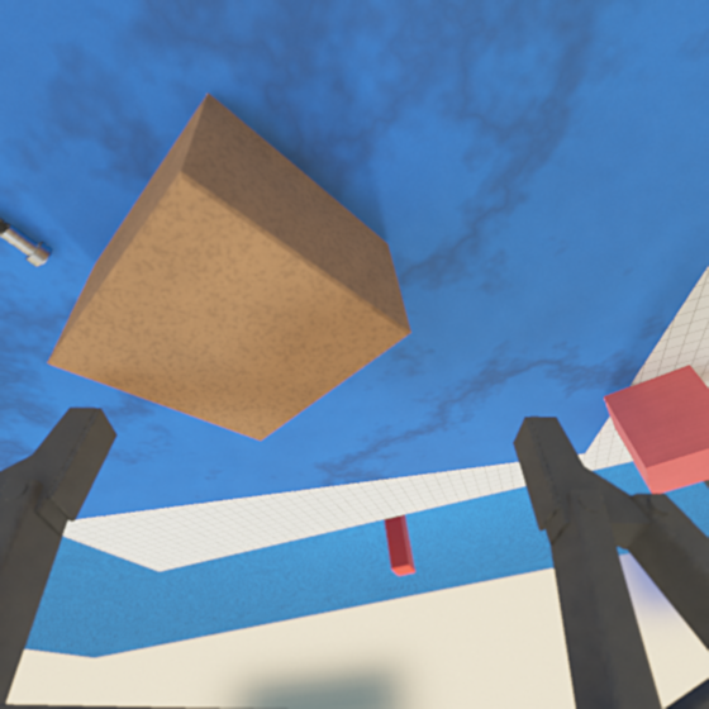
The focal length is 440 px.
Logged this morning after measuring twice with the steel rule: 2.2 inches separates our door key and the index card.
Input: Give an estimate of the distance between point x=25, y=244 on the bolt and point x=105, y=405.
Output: 3.7 inches
